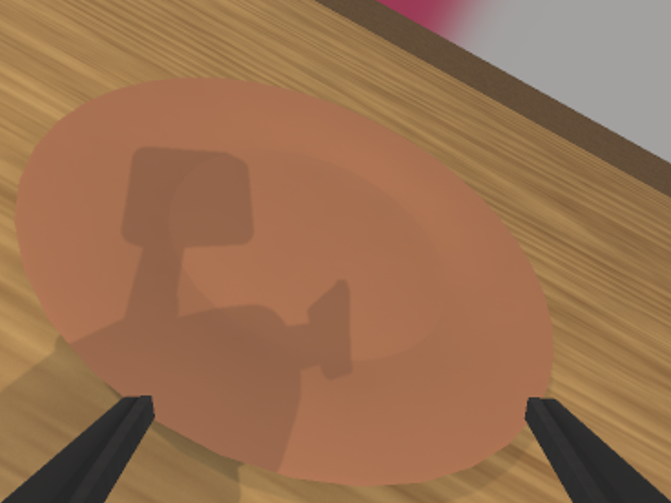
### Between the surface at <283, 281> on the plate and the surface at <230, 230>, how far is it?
That's roughly 1.5 inches.

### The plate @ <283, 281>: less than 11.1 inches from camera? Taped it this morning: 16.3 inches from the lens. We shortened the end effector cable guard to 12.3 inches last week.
No.

